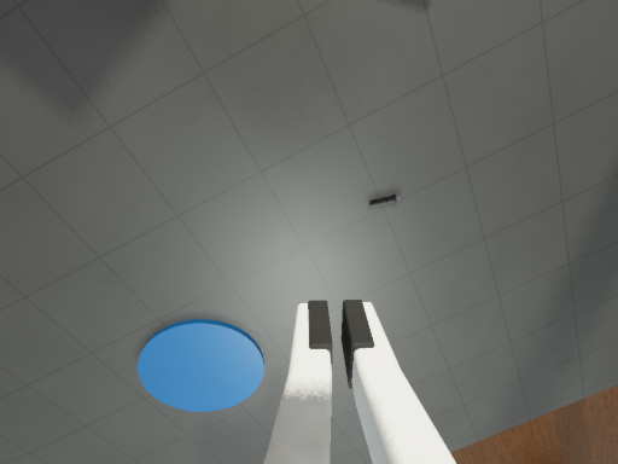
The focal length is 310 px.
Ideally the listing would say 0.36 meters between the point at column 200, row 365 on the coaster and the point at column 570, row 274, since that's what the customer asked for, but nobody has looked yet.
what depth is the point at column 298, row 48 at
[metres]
0.145 meters
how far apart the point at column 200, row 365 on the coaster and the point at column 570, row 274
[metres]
0.273 meters
